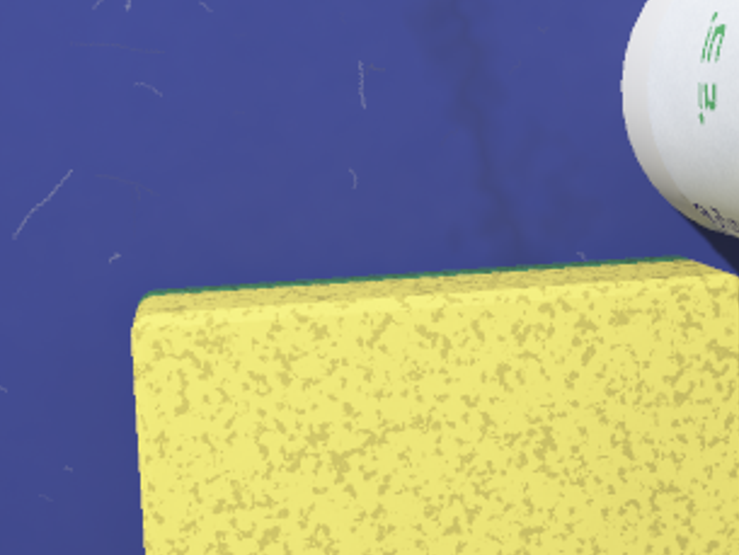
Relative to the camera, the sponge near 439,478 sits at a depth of 0.225 m.
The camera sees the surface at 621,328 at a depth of 0.226 m.
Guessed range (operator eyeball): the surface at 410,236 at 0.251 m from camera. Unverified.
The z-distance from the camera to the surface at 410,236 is 0.248 m.
